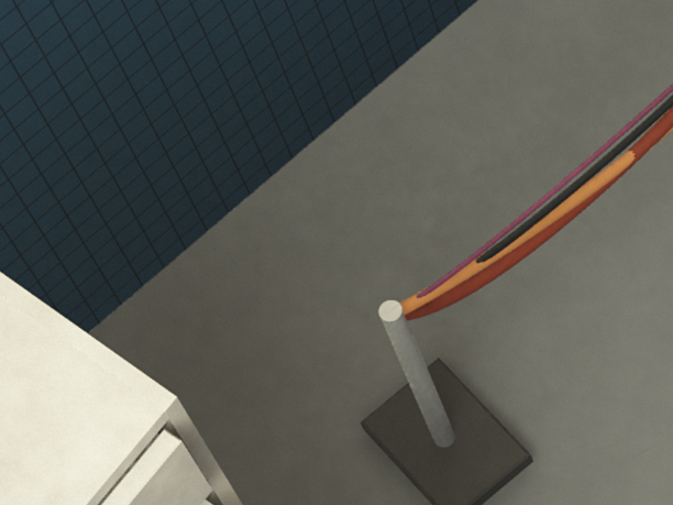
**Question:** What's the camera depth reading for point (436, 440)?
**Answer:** approx. 1.89m

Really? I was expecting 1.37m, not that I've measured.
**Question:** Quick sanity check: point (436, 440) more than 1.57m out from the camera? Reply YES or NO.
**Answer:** YES

